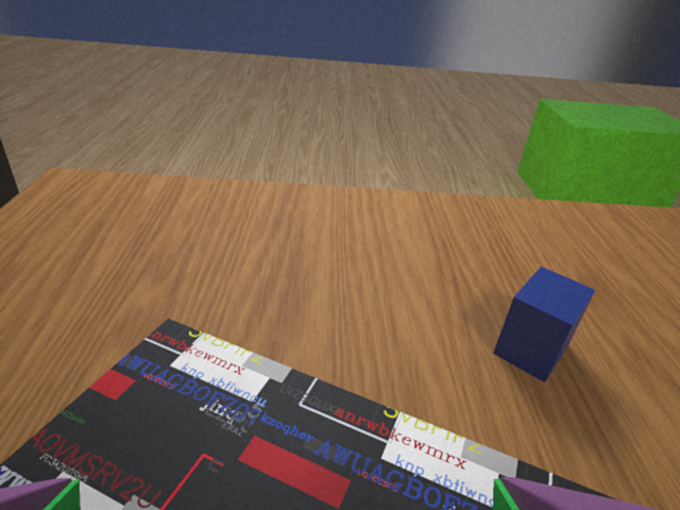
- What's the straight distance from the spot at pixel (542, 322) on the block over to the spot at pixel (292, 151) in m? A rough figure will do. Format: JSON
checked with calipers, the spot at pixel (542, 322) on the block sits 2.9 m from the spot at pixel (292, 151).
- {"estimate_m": 2.9}
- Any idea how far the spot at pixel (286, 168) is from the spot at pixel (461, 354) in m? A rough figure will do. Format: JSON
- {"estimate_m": 2.61}
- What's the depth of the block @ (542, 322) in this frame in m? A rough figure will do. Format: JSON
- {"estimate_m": 0.35}
